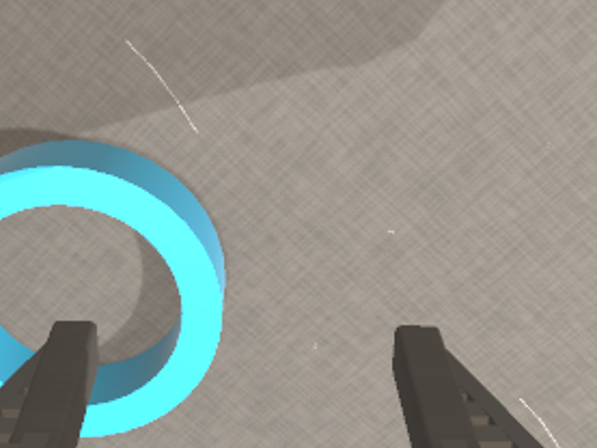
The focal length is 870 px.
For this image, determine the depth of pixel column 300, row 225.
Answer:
Pixel column 300, row 225 has a depth from the camera of 303 millimetres.
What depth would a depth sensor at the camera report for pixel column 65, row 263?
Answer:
The camera is separated from pixel column 65, row 263 by 307 millimetres.
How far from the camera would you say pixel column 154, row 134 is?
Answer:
Pixel column 154, row 134 sits 287 millimetres from the camera.
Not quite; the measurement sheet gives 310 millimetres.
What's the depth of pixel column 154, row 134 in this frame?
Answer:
The camera is separated from pixel column 154, row 134 by 310 millimetres.
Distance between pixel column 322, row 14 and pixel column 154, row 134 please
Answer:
Pixel column 322, row 14 and pixel column 154, row 134 are 74 millimetres apart.
